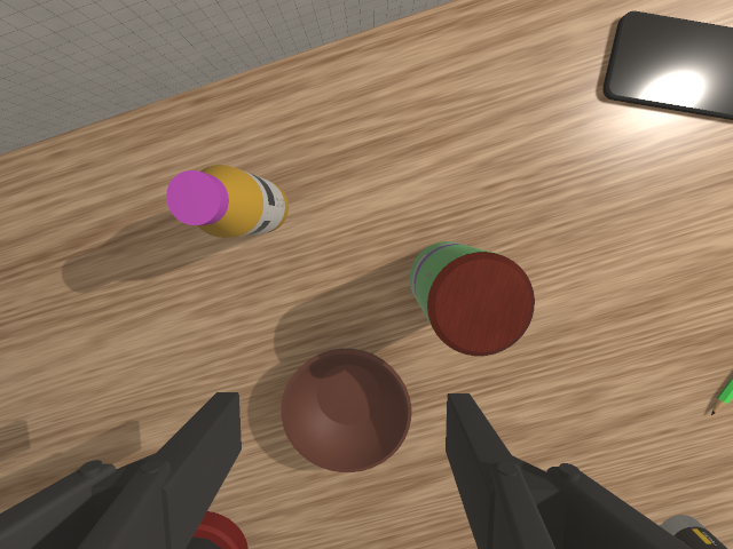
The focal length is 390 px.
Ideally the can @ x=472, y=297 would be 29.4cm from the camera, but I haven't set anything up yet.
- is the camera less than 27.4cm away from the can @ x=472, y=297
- Yes
